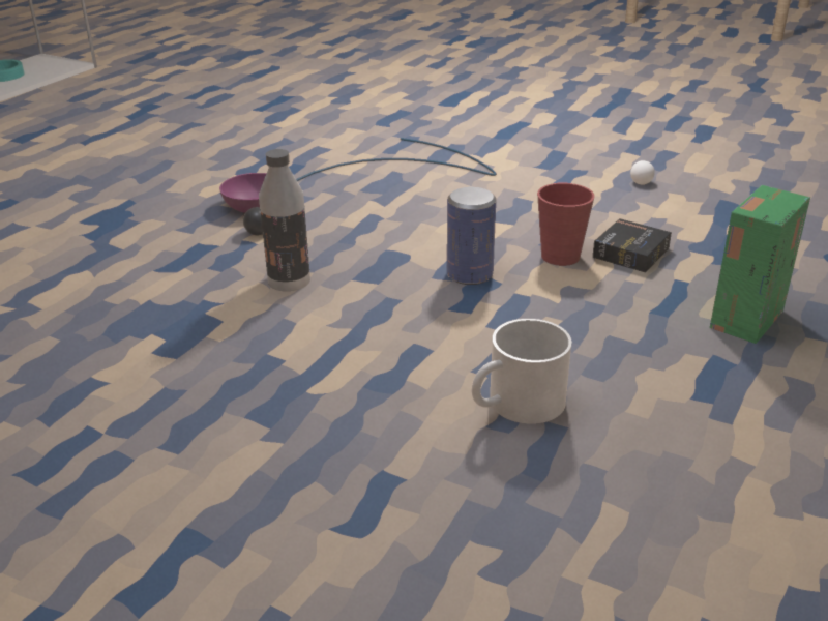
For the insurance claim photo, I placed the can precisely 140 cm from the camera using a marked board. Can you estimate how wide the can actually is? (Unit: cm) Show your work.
Depth ~ 140.0 cm (as stated)
Edges: (448, 235), (494, 236)
Size in the image = sqrt((494 - 448)**2 + (236 - 235)**2) = 46 px
Focal length ~ 910 px
Physical size = depth * size in the image / focal length = 140.0 * 46 / 910 = 7.1 cm
